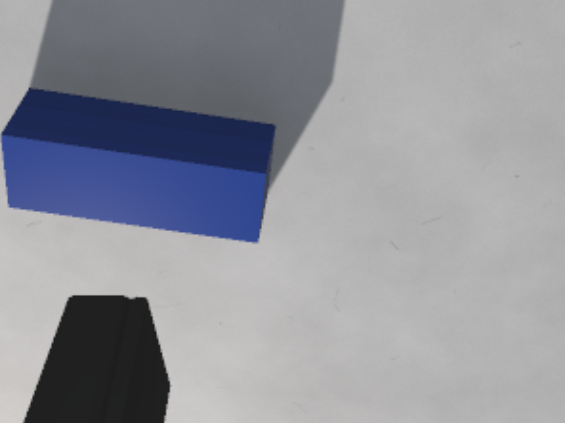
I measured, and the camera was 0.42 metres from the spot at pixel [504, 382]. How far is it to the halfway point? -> 0.21 metres.
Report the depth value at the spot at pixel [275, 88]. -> 0.337 metres.
